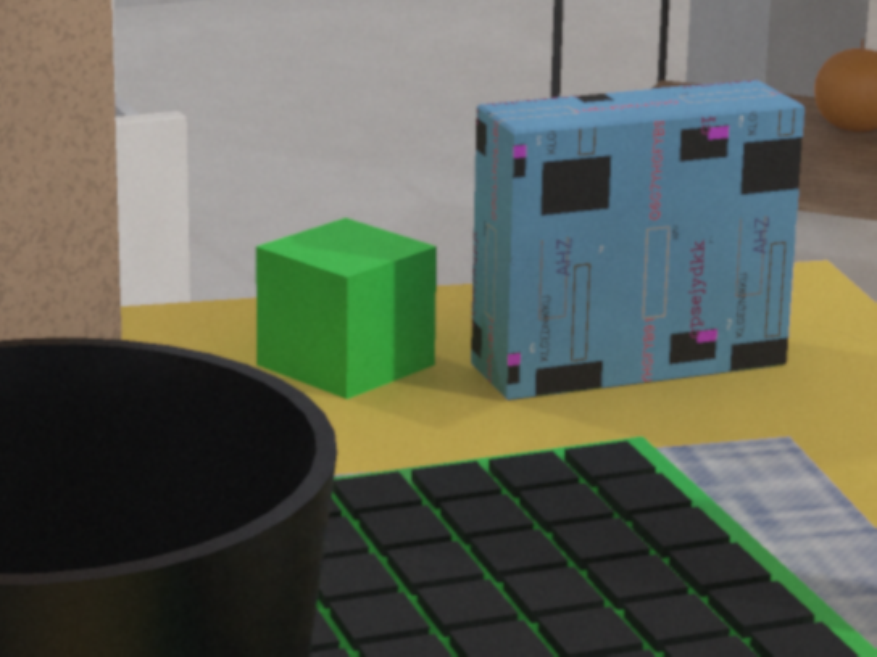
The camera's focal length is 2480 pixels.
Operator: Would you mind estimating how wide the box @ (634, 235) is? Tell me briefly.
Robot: Roughly 8.6 cm.
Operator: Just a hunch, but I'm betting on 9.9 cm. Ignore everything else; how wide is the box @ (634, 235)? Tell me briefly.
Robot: 8.6 cm
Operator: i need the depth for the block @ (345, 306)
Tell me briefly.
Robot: Close to 64.3 cm.
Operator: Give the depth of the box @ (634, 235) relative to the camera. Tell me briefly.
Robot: Estimated at 64.7 cm.
